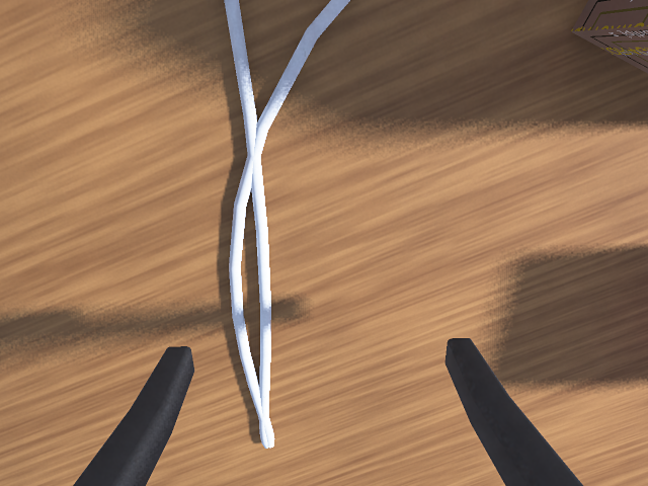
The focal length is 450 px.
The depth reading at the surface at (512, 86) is 13 centimetres.
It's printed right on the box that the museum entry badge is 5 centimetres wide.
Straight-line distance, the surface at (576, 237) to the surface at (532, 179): 3 centimetres.
